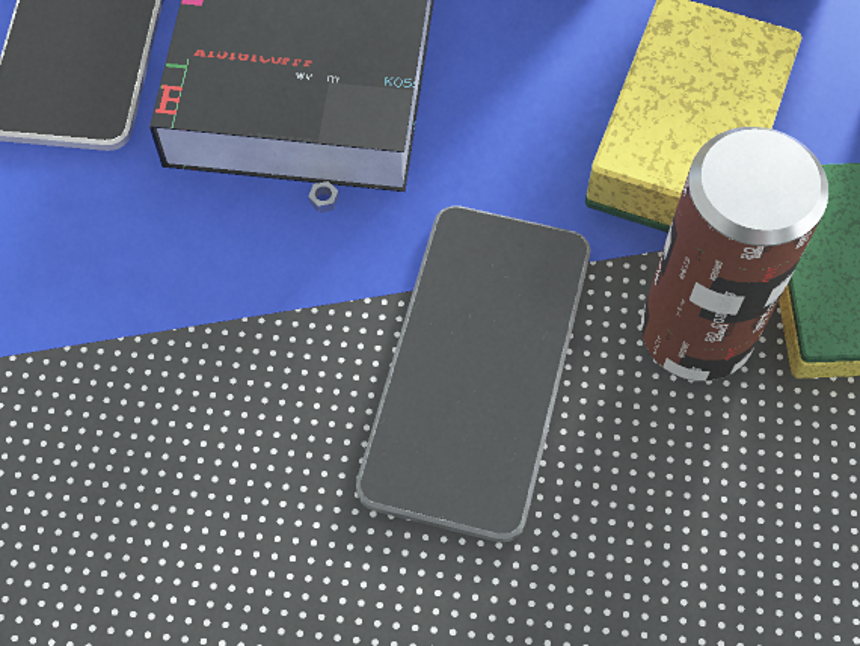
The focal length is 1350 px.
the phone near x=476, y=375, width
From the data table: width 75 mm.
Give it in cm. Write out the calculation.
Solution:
True span = 7.5 cm, as given
So the width is 7.5 cm.
